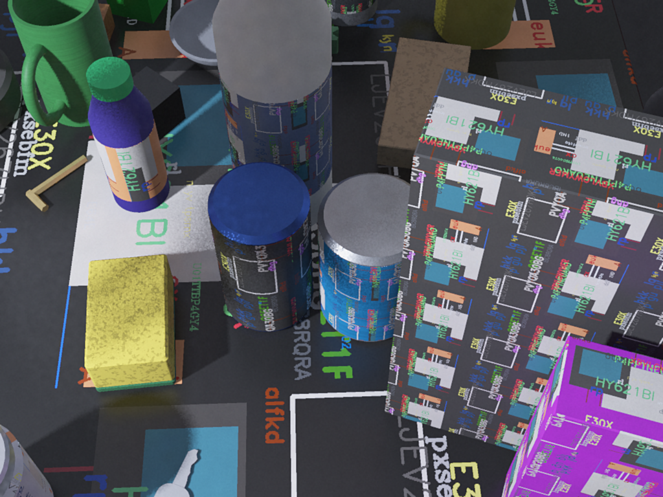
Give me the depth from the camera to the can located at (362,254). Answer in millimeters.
592 millimeters

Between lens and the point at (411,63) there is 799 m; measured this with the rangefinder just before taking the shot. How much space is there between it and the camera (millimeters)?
799 m can't be right. It looks like about 799 millimeters.

